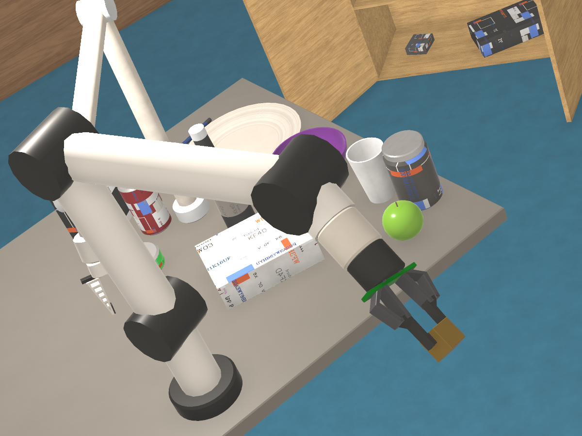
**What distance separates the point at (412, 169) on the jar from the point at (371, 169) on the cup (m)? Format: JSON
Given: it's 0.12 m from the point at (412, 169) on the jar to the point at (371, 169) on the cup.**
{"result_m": 0.12}

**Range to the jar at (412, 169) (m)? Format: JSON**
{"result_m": 2.74}

